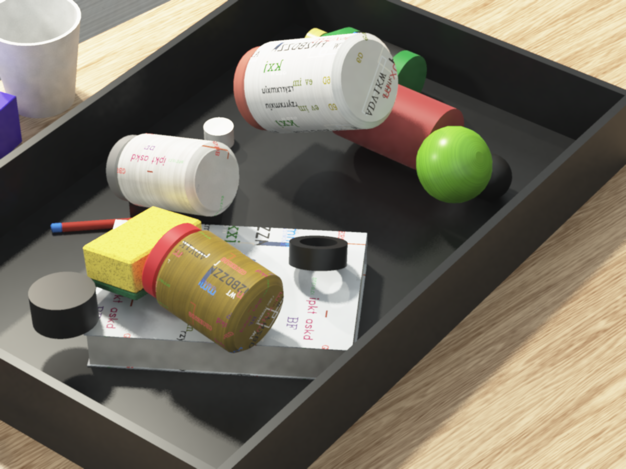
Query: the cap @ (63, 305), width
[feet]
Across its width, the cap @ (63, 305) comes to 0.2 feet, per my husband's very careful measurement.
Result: 0.2
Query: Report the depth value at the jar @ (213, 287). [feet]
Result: 6
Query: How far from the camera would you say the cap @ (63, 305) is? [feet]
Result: 6.1
